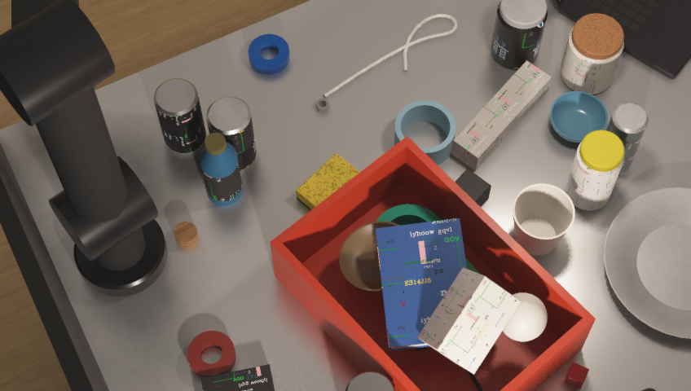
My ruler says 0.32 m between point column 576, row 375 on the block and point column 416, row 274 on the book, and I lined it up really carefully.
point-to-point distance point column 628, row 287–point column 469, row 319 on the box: 0.39 m.
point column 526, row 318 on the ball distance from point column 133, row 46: 1.73 m.
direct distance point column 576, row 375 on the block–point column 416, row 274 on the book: 0.32 m.
